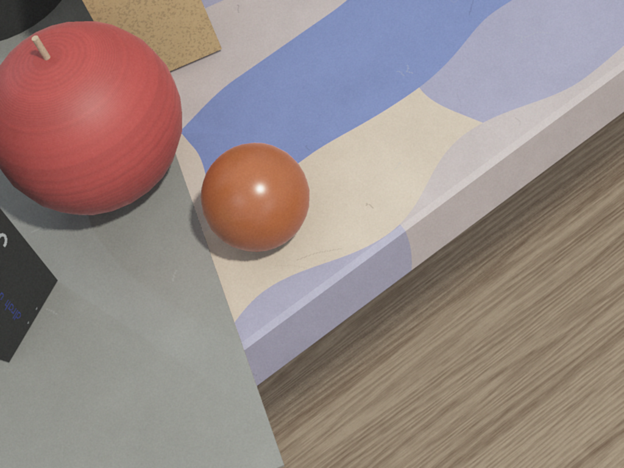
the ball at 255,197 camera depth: 38.9 cm
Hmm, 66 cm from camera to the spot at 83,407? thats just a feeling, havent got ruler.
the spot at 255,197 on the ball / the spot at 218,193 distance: 1.4 cm
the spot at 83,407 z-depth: 39.8 cm
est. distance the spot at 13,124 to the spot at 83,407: 10.4 cm
